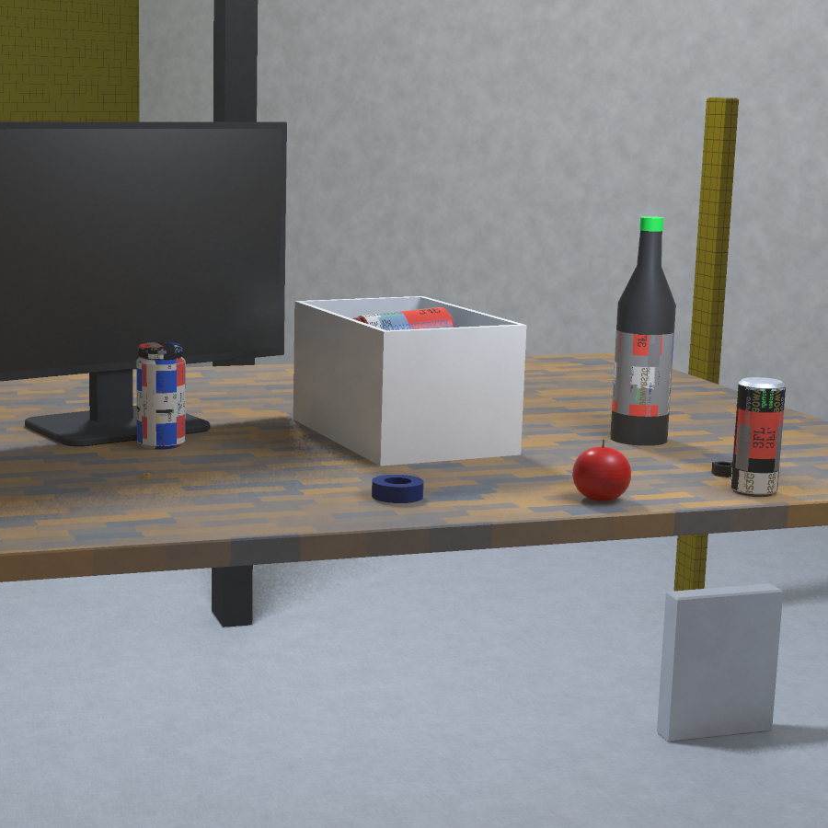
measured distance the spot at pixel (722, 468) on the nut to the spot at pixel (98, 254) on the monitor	0.85 metres.
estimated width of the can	0.05 metres.
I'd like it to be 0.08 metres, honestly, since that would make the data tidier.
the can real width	0.05 metres.
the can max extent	0.14 metres.
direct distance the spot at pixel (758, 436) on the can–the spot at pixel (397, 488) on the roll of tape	0.43 metres.
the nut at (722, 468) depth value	1.9 metres.
